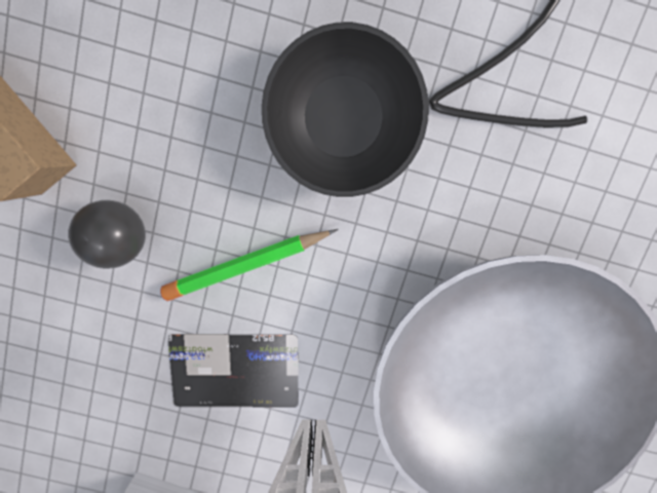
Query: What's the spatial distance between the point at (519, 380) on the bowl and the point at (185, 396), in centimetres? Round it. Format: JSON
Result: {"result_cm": 23}
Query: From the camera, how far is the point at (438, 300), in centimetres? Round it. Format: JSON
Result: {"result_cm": 26}
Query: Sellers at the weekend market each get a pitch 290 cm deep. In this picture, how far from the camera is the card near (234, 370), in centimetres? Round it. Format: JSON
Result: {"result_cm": 29}
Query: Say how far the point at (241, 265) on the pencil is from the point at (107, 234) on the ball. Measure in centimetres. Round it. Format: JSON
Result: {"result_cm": 7}
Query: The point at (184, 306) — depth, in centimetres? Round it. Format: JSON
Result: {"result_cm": 28}
